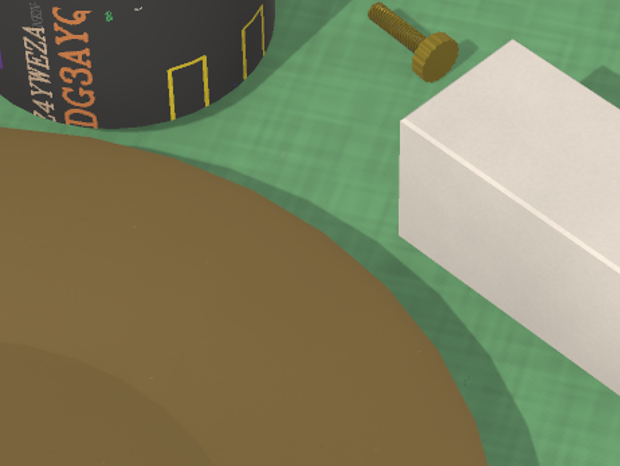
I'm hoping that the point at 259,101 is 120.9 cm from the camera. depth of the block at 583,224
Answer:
Approximately 53.5 cm.
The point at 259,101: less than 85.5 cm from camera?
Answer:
yes
